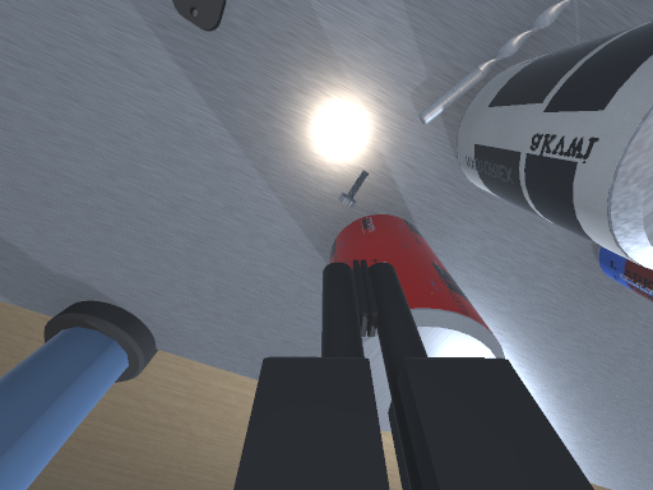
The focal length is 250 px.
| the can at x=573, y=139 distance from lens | 8 cm |
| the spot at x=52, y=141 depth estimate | 17.2 cm |
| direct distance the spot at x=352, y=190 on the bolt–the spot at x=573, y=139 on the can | 10.9 cm |
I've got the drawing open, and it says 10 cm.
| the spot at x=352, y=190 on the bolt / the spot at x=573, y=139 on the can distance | 10 cm |
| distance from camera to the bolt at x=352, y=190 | 15.6 cm |
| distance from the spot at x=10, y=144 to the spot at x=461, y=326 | 26.8 cm |
